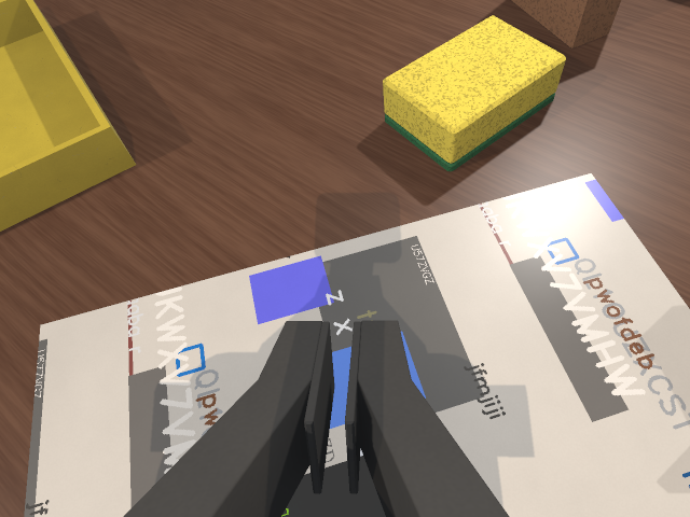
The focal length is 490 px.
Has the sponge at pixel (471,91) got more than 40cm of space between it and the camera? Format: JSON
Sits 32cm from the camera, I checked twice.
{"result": false}
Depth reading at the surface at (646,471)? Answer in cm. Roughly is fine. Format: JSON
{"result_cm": 22}
